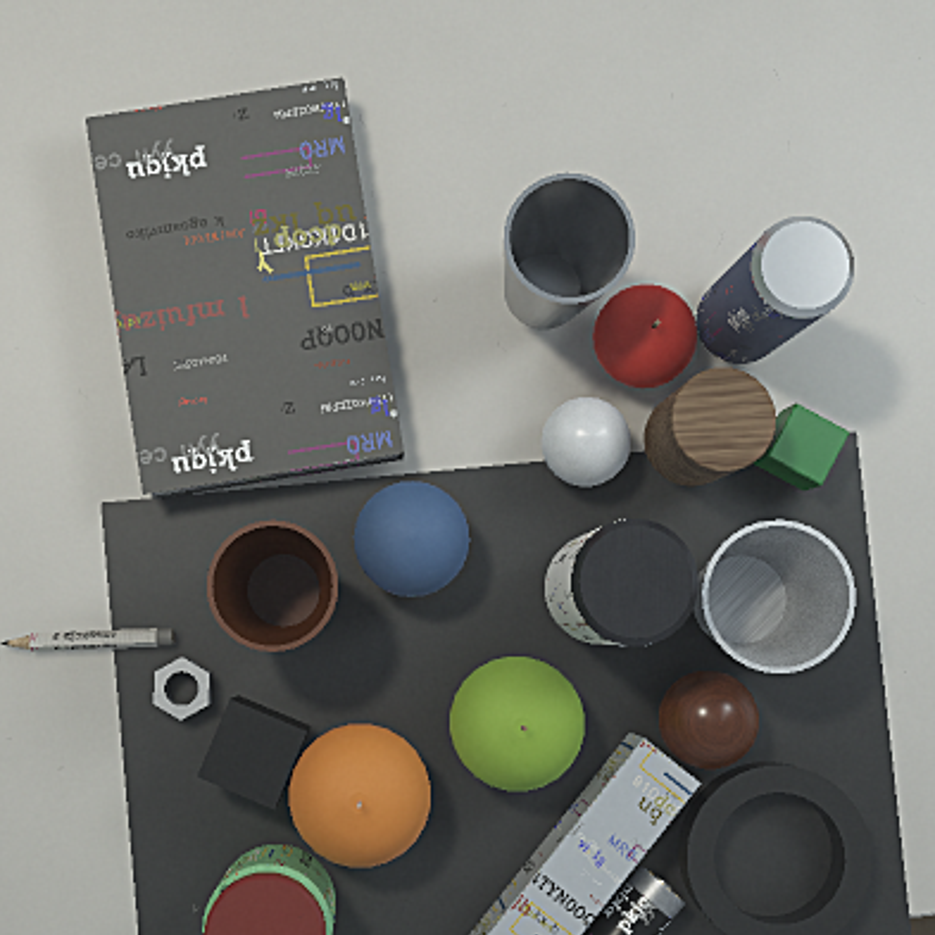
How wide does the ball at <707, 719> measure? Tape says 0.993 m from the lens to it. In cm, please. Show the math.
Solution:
Depth: about 99.3 cm (from the question)
Edges: (660, 719), (757, 719)
Size in pixels = 757 - 660 = 97 px
Focal length: about 1410 px
Actual size = depth * size in pixels / focal length = 99.3 * 97 / 1410 = 6.8 cm
